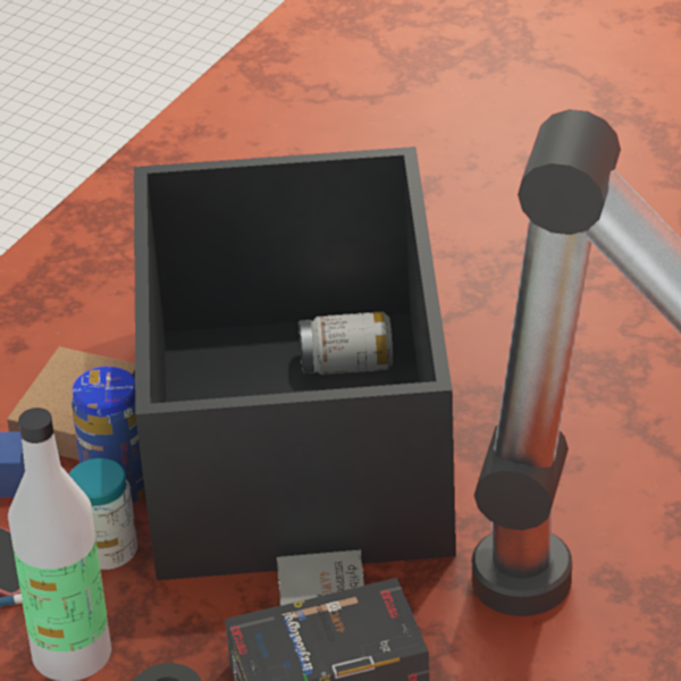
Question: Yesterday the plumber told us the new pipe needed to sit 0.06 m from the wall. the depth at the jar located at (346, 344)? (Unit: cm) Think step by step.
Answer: True size: about 9.6 cm
Endpoints: (301, 347), (390, 340)
Apparent size = sqrt((390 - 301)^2 + (347 - 340)^2) = 89 px
Focal length: about 2670 px
Depth = focal length * true size / apparent size = 2670 * 9.6 / 89 = 288.0 cm
